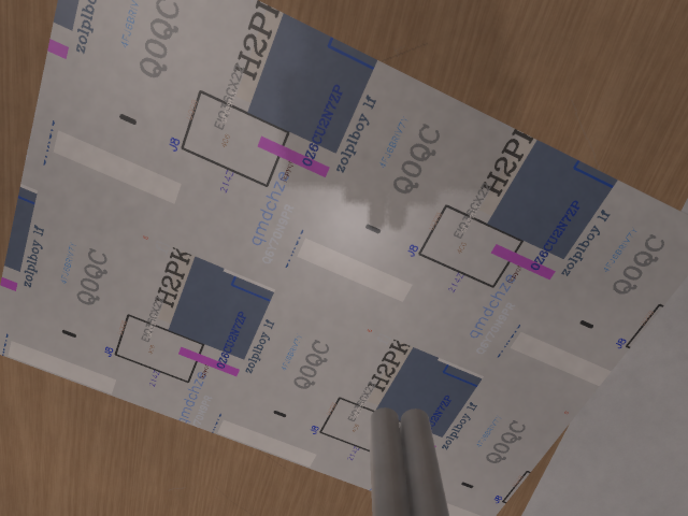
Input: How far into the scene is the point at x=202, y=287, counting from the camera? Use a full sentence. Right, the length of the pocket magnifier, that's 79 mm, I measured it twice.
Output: The distance between the lens and the point at x=202, y=287 is 230 mm.
